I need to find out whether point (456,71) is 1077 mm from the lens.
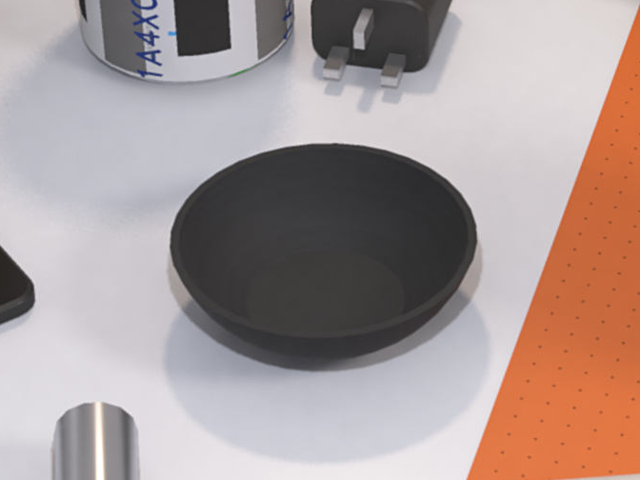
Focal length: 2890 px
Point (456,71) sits 1090 mm from the camera.
